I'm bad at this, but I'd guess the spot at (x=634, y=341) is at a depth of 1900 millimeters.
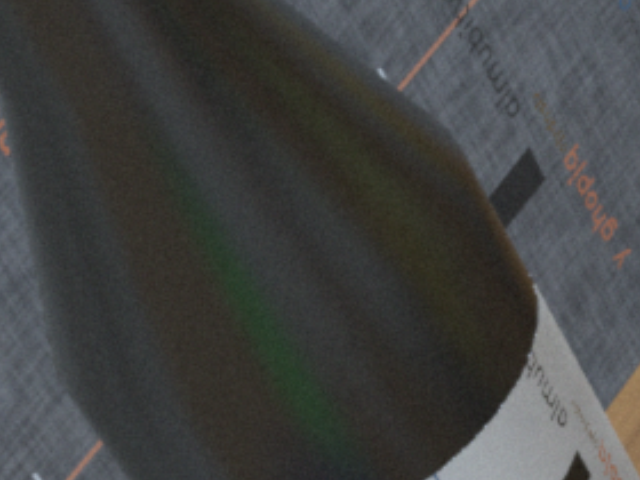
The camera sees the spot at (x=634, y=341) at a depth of 952 millimeters.
